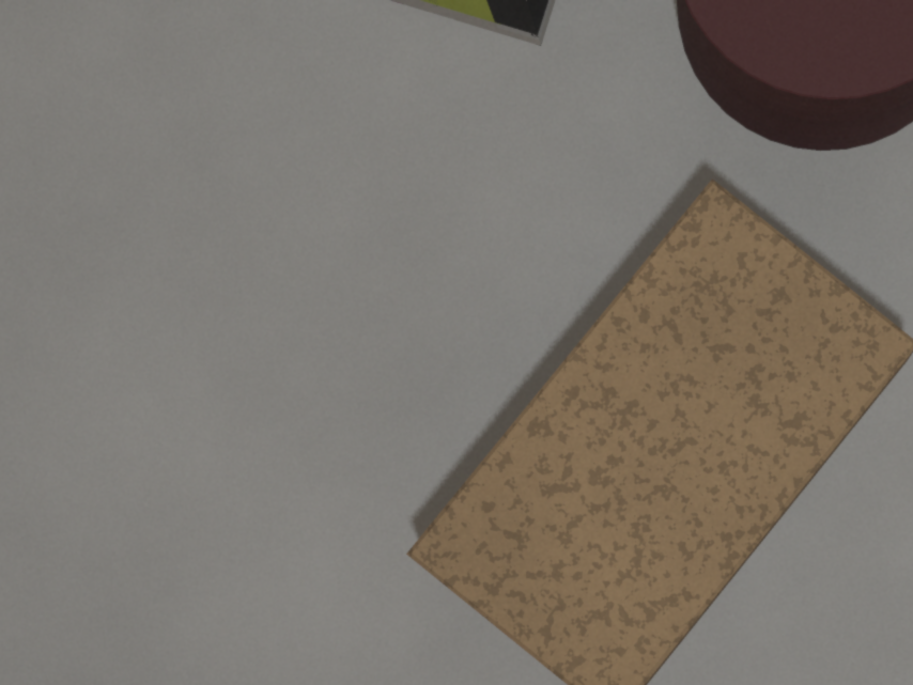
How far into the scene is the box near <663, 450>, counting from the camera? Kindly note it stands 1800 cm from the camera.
1800 cm can't be right. It looks like about 49.3 cm.

